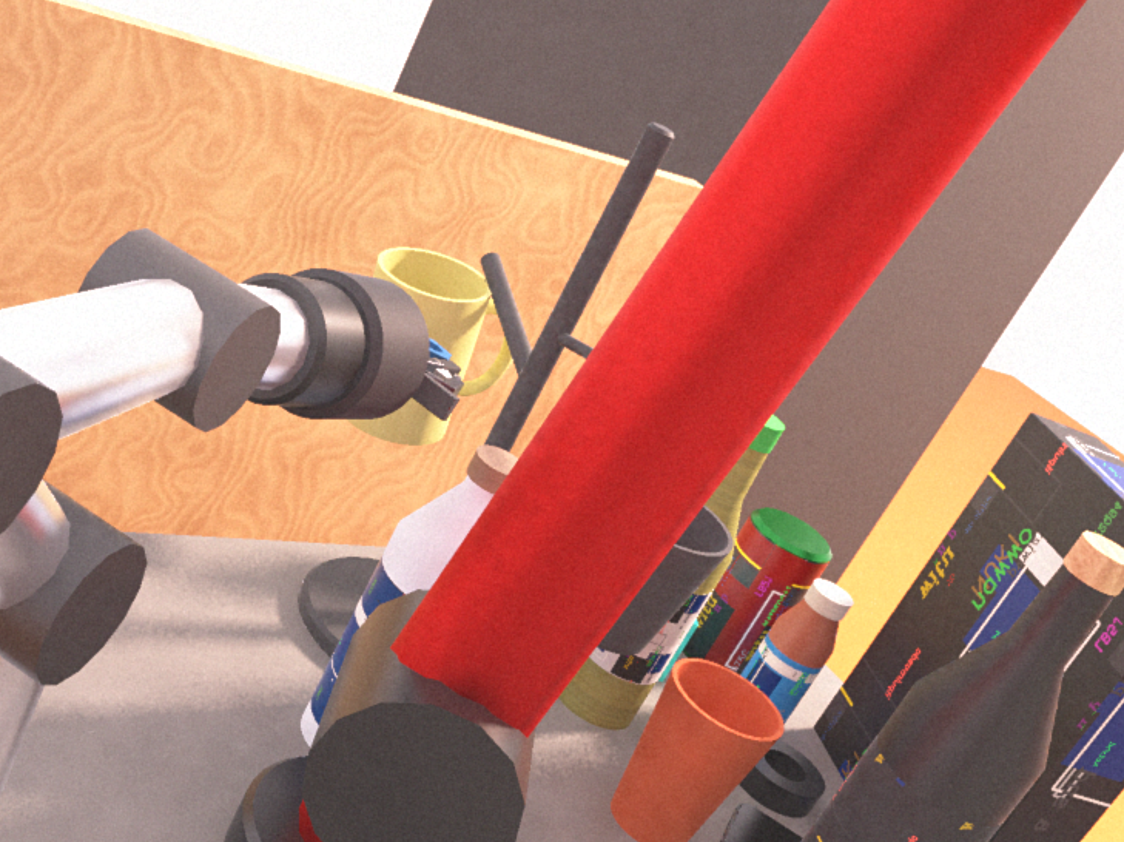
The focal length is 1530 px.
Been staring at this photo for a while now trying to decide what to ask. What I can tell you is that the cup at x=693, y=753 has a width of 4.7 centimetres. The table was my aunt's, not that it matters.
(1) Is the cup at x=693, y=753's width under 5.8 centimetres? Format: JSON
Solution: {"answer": true}
